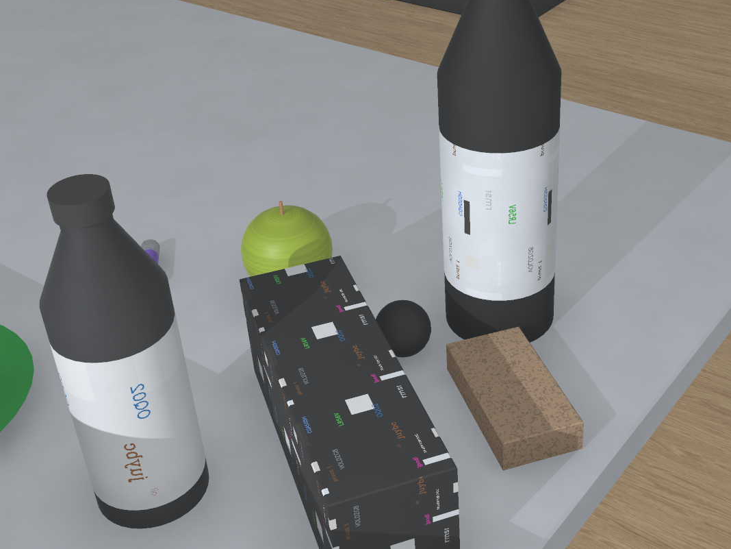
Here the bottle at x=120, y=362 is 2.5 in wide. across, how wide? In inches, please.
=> 2.5 in
